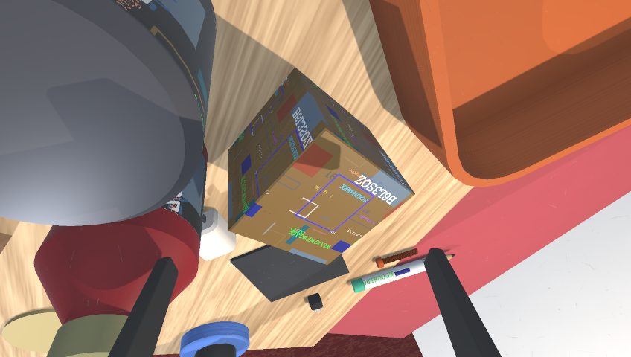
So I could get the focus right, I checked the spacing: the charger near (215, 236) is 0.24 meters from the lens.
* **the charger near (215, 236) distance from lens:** 0.24 meters
